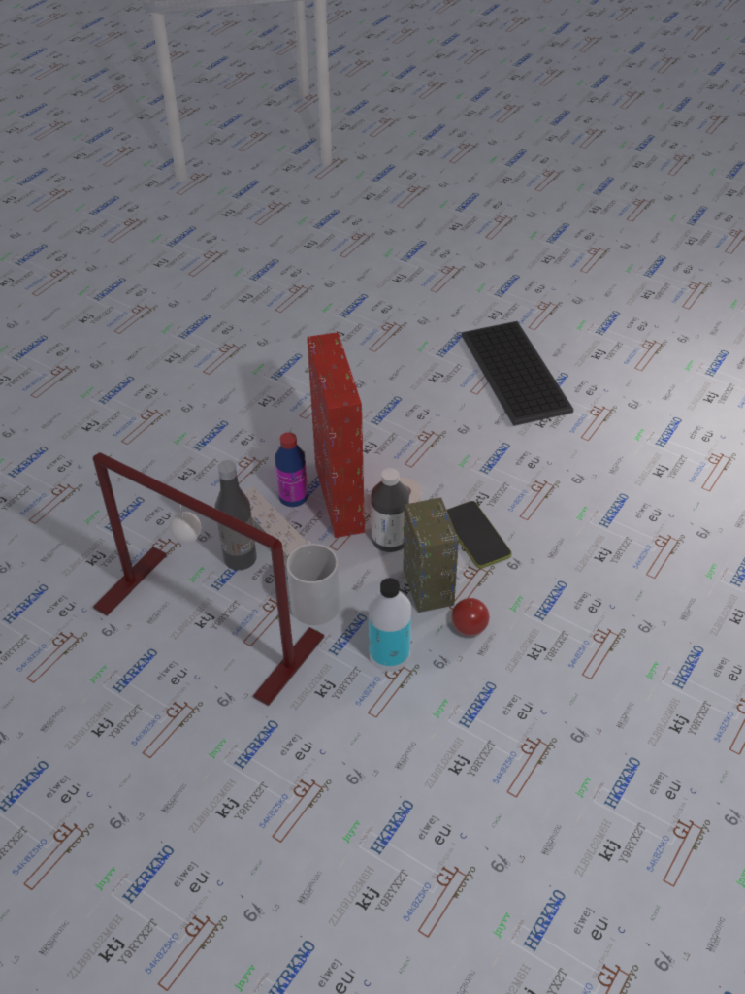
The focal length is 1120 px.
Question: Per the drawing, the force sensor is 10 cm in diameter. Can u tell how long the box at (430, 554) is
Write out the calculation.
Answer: Distance ~ 189.0 cm
Edges: (431, 499), (431, 610)
Apparent span = 610 - 499 = 111 px
Actual span = distance * apparent span / focal length = 189.0 * 111 / 1120 = 18.7 cm
